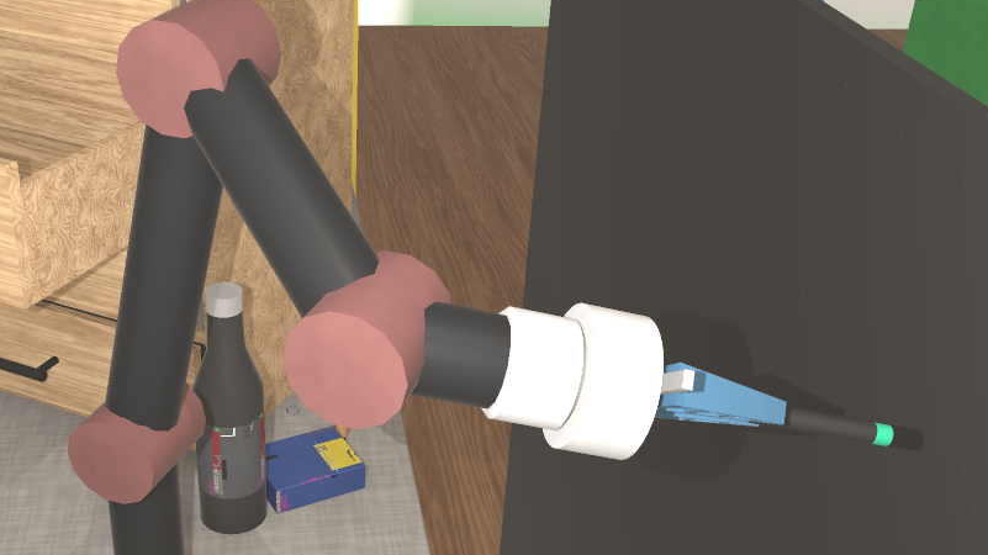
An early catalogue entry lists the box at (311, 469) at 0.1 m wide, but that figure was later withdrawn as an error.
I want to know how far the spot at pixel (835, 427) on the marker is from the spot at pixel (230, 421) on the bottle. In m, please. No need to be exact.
Approx. 0.51 m.
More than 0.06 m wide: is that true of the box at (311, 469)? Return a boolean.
True
